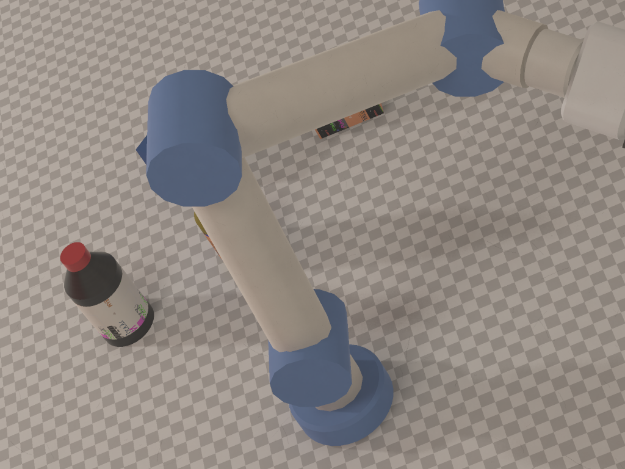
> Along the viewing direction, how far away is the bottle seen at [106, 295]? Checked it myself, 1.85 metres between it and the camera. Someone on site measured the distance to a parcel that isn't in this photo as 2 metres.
1.85 metres.
